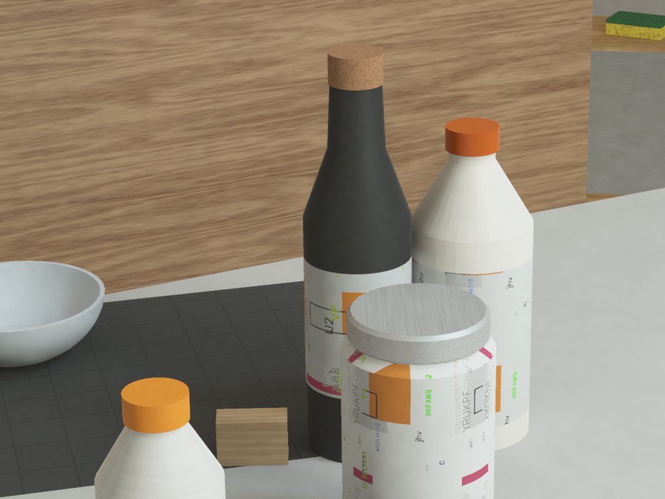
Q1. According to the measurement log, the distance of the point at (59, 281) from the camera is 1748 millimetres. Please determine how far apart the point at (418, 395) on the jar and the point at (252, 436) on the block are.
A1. 250 millimetres.

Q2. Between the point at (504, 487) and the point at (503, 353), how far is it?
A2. 102 millimetres.

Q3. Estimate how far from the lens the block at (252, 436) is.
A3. 1484 millimetres.

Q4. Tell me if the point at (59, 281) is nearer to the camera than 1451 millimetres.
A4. Nope.

